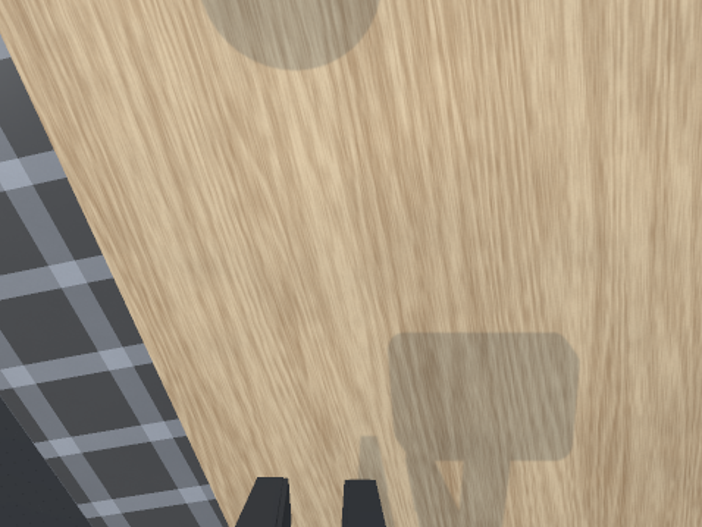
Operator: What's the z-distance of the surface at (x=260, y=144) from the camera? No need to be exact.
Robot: 20 centimetres
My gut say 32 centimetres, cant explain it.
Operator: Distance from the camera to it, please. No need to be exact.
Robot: 20 centimetres
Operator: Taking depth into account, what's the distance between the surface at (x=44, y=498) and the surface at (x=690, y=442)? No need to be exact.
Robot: 167 centimetres
